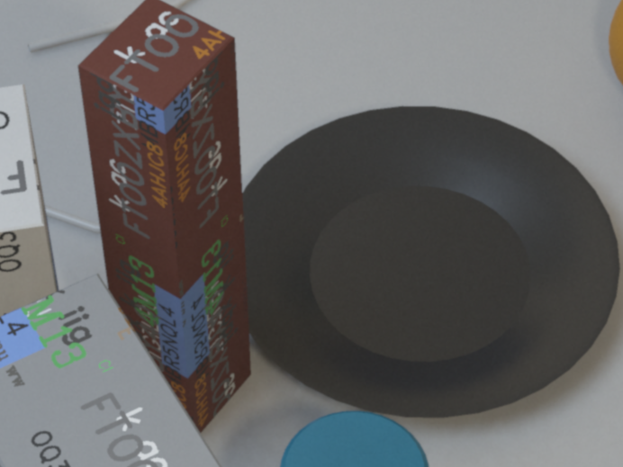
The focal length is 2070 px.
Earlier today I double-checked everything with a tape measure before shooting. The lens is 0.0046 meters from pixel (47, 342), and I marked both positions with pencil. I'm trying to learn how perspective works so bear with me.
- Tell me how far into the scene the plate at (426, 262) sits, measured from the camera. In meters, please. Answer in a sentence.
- Its depth is about 0.958 meters.
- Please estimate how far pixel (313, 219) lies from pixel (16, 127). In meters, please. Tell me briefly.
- About 0.232 meters apart.
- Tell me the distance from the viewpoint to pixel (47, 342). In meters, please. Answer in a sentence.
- That 0.0046 meters doesn't fit this picture. I'd estimate 0.569 meters.
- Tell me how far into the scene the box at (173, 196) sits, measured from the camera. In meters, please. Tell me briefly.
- 0.77 meters from the camera.
